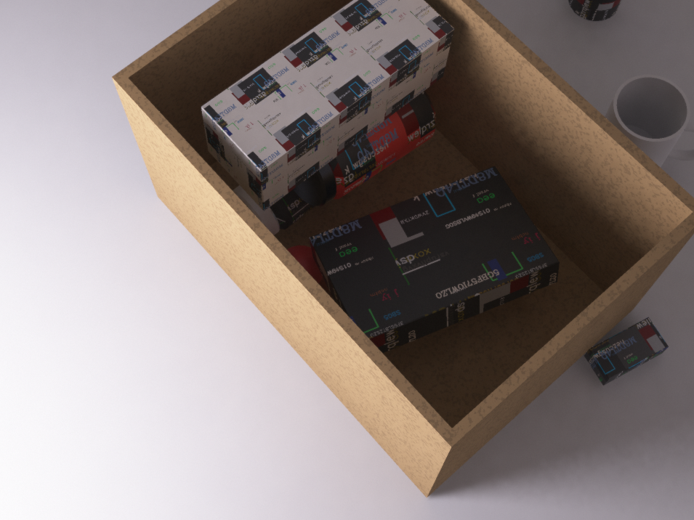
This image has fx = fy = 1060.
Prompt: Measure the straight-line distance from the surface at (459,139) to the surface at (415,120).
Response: 4.1in

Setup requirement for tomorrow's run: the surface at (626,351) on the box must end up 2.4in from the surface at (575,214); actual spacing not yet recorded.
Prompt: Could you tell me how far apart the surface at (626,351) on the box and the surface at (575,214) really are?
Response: 5.1in

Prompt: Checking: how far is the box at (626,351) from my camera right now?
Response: 37in

